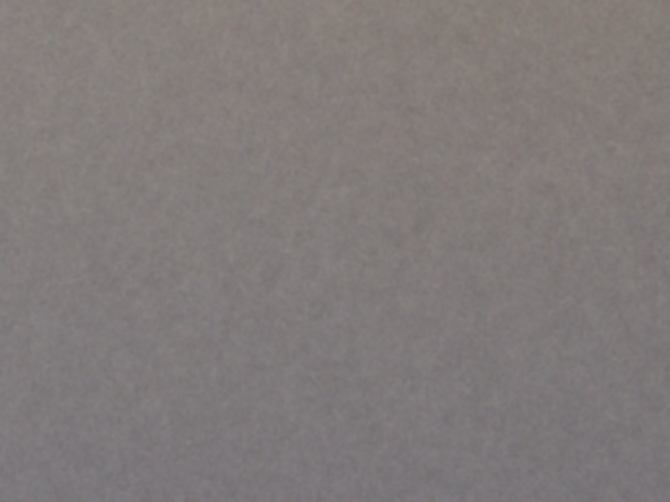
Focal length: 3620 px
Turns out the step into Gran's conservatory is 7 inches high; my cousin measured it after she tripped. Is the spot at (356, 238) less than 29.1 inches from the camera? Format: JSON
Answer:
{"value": true}
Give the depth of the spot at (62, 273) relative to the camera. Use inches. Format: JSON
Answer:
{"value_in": 22.7}
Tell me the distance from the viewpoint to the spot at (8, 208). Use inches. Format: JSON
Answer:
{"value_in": 22.7}
